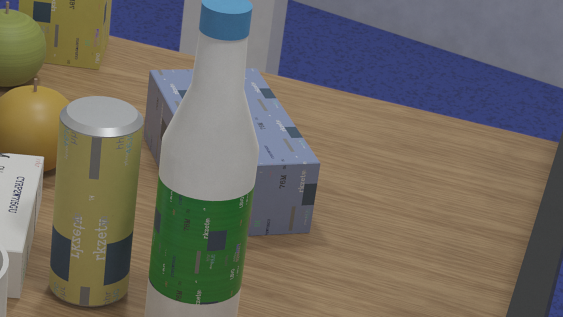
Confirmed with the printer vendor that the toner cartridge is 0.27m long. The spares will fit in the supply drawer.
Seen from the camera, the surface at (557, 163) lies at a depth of 1.01m.
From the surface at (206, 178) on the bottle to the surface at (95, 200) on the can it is 0.09m.
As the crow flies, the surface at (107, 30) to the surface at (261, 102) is 0.25m.
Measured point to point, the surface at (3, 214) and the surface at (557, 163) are 0.37m apart.
